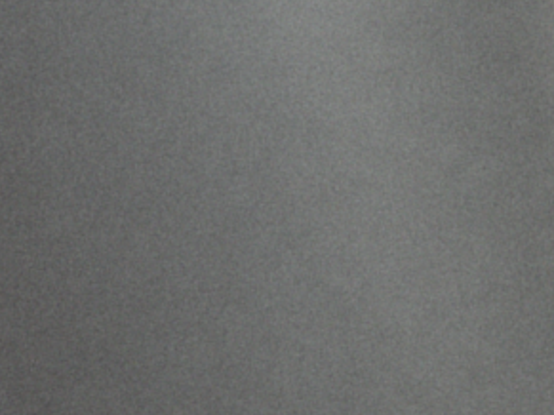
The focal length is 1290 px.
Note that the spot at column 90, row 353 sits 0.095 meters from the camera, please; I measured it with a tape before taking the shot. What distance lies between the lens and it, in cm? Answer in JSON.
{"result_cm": 9.5}
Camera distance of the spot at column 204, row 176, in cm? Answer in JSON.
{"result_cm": 9}
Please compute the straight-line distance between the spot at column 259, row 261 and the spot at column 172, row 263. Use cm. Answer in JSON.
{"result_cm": 0.6}
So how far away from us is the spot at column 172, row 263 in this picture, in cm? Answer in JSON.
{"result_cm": 9.1}
